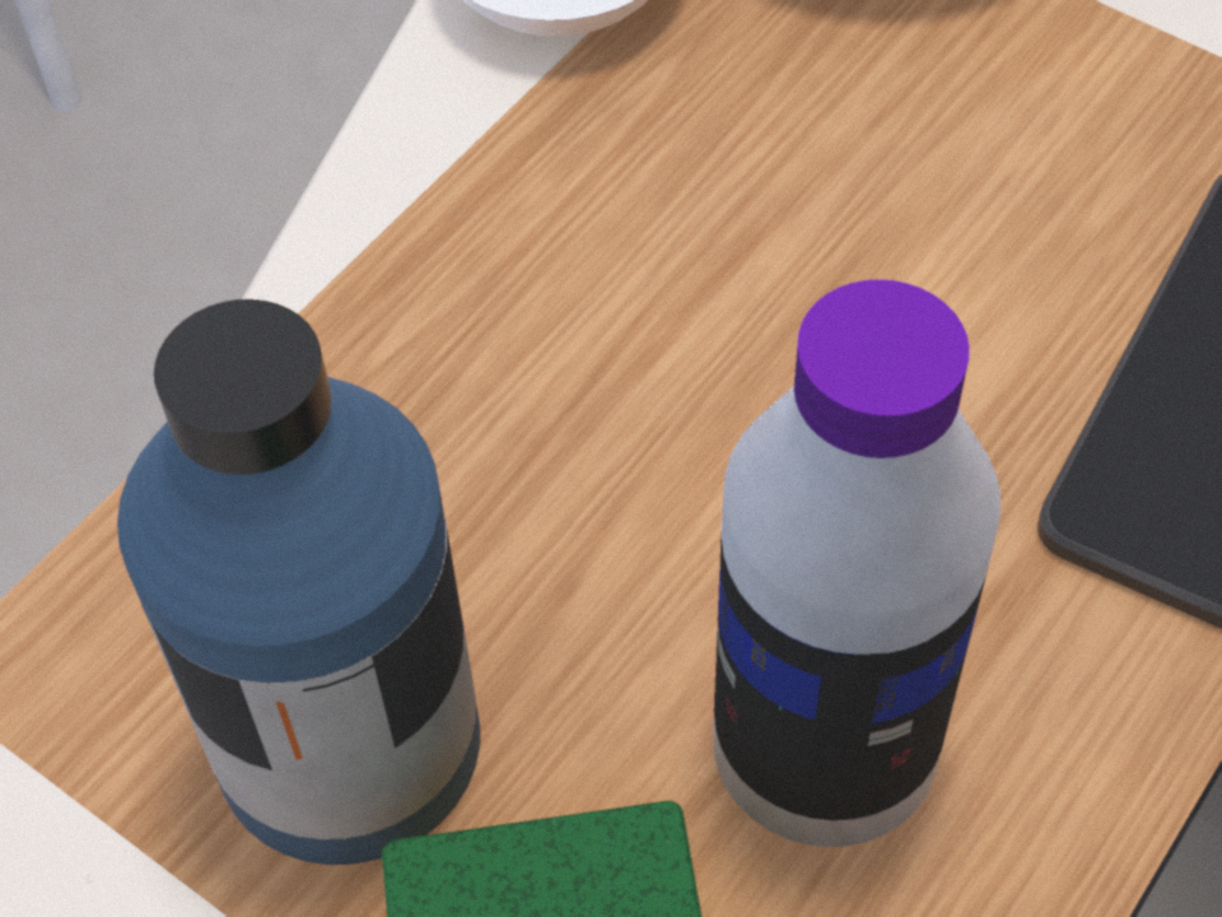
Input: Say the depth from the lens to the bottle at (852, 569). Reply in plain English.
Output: About 370 millimetres from the camera.
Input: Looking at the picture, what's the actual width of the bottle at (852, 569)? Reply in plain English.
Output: roughly 52 millimetres
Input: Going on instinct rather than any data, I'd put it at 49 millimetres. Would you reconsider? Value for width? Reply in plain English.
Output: Looks like 52 millimetres.
